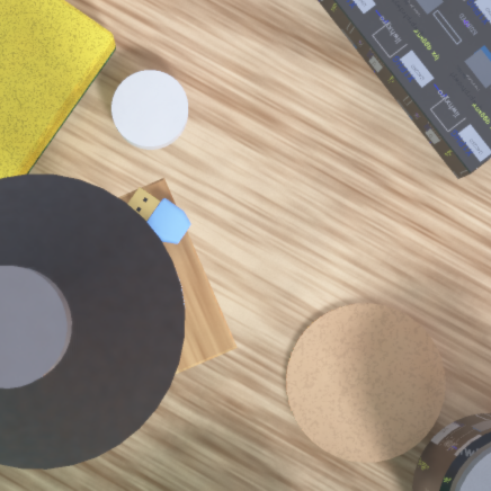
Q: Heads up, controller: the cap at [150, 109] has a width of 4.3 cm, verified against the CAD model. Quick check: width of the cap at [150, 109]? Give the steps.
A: True size ≈ 4.3 cm (your figure)
Answer: 4.3 cm
